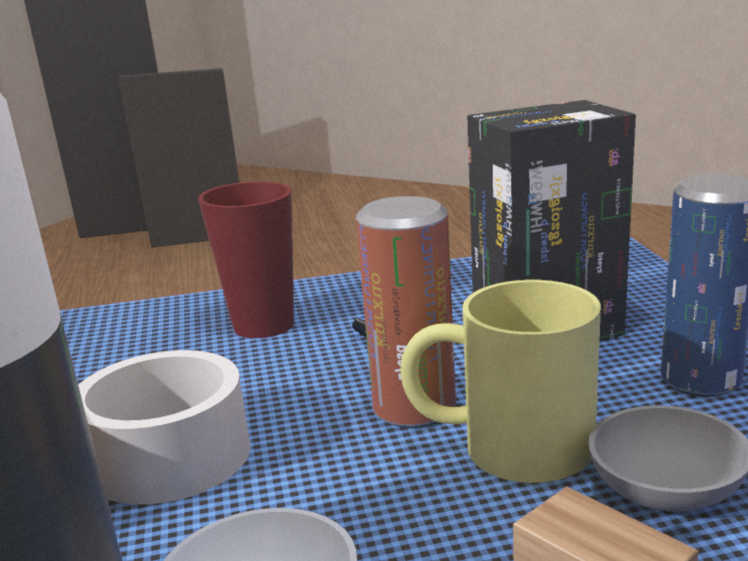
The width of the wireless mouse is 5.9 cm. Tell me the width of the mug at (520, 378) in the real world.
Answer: 11 cm
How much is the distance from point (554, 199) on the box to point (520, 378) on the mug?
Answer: 16.8 cm
